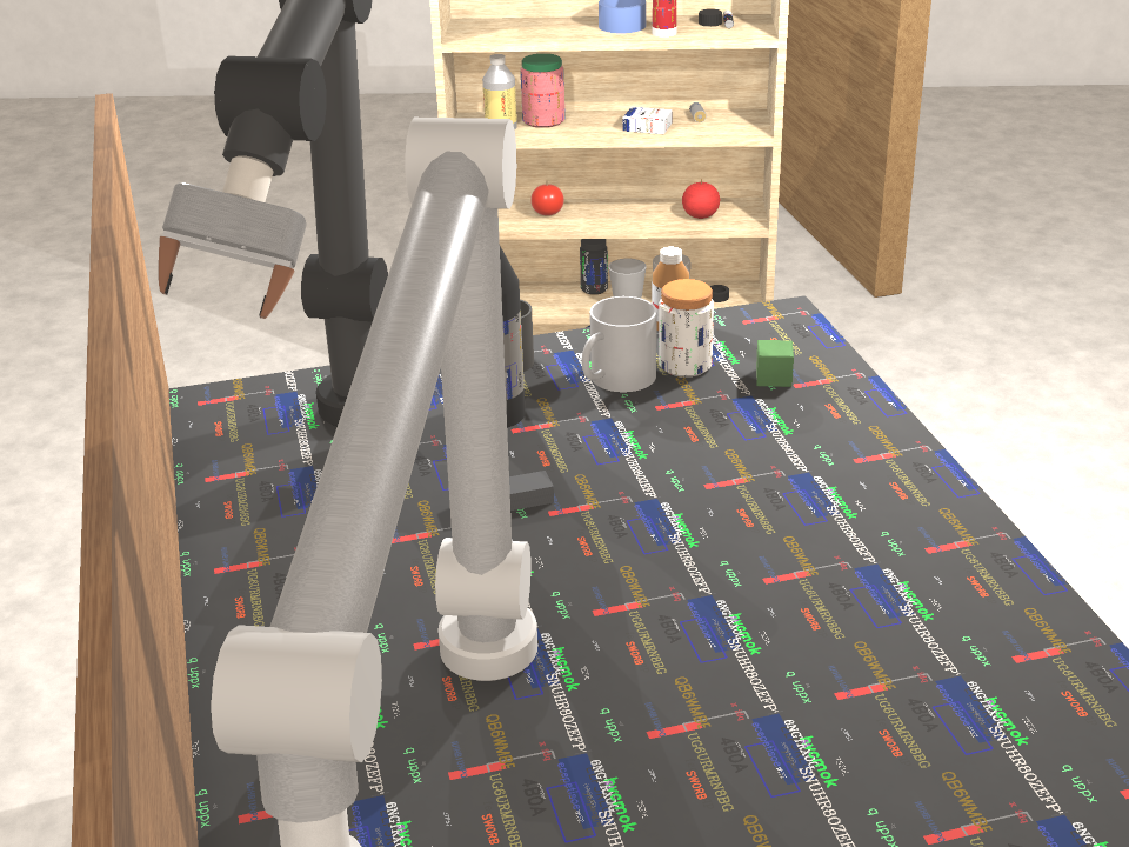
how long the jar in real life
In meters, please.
0.13 m
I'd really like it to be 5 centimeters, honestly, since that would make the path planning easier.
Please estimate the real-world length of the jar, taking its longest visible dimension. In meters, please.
0.13 m
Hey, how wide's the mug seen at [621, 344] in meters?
0.09 m
